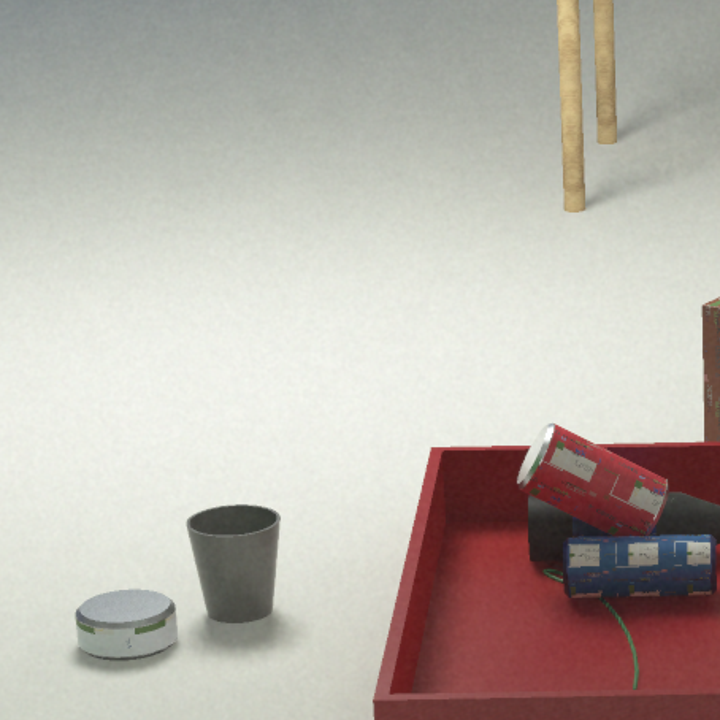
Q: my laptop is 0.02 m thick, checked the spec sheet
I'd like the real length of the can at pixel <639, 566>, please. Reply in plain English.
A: The longest visible dimension of the can at pixel <639, 566> is 0.13 m.
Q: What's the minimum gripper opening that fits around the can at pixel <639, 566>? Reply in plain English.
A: The span of the can at pixel <639, 566> from edge to edge is 0.05 m.
